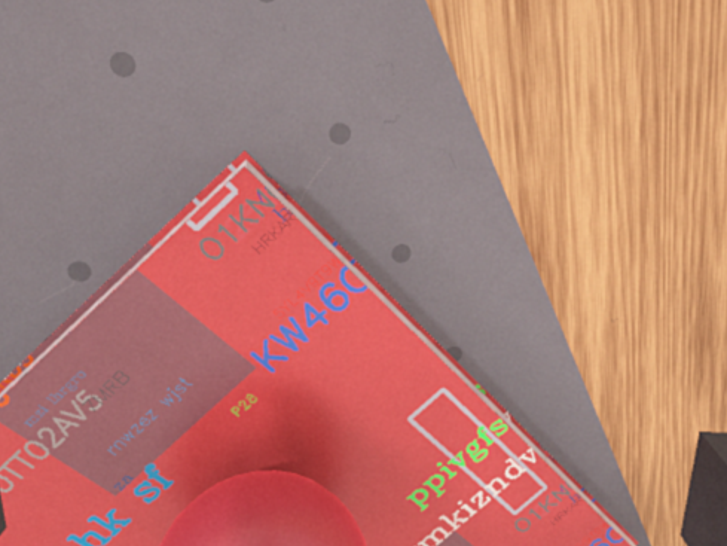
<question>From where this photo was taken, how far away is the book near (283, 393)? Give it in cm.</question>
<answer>I'd estimate 18.7 cm.</answer>
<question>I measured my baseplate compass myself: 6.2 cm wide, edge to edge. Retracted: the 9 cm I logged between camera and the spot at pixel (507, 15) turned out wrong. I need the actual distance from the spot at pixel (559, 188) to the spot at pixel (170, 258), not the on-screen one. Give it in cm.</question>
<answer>I'd say 11.8 cm.</answer>
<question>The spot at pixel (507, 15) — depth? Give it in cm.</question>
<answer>I'd estimate 18.3 cm.</answer>
